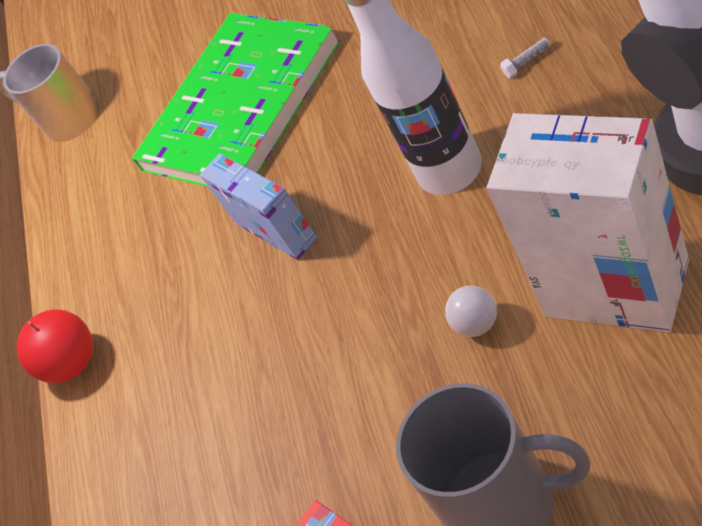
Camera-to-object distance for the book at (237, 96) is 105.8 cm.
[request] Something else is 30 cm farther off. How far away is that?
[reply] 135.8 cm.
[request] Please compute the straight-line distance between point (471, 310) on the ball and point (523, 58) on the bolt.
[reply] 25.4 cm.
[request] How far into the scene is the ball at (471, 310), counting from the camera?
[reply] 82.3 cm.
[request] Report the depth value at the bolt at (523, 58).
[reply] 97.1 cm.
